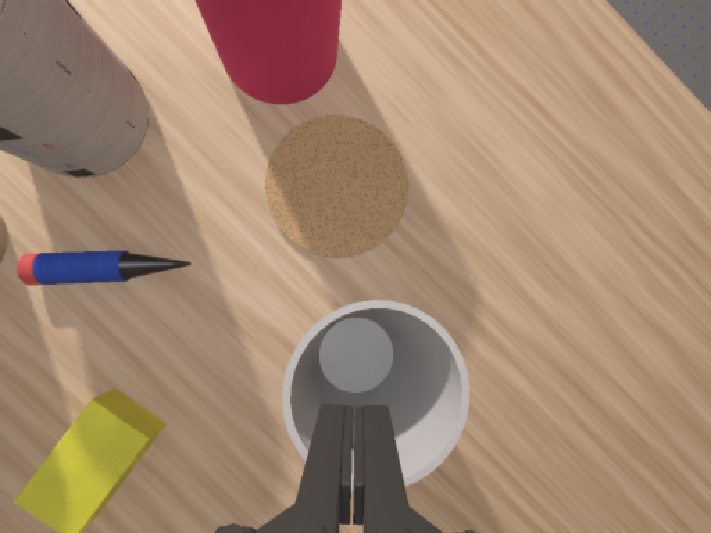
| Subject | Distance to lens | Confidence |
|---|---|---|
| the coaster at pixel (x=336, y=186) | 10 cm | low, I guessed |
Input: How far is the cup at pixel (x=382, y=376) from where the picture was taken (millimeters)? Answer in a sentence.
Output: The camera is 229mm from the cup at pixel (x=382, y=376).
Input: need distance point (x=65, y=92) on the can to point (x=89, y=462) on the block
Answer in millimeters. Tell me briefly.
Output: Approximately 175mm.
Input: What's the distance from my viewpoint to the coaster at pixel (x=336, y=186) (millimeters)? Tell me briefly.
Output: Approximately 232mm.
